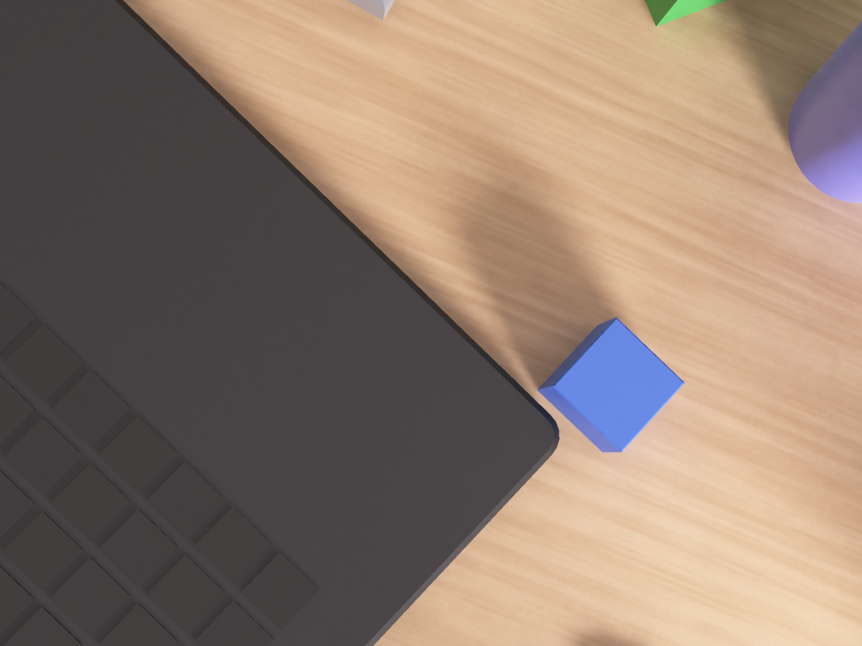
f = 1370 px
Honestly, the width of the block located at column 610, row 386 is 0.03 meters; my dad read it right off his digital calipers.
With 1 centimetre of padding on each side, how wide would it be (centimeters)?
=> 5 centimetres
